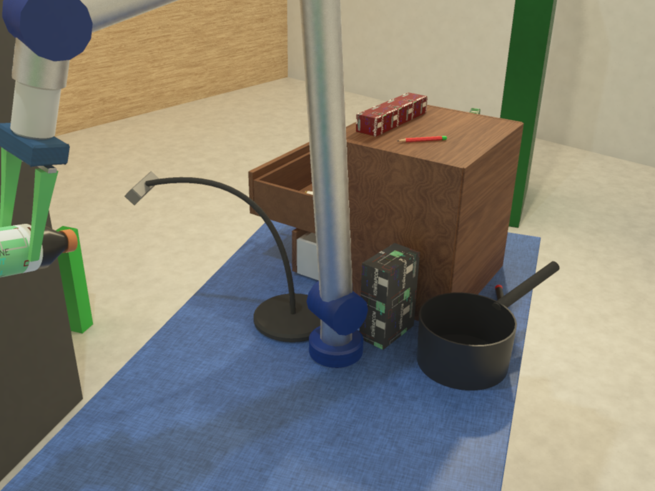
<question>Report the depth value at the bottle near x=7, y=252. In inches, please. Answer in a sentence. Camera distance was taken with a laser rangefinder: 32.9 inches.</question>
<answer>The depth is 32.9 inches.</answer>
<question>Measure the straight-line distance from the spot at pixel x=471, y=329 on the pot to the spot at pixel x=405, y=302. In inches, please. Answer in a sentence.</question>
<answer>I get 5.5 inches.</answer>
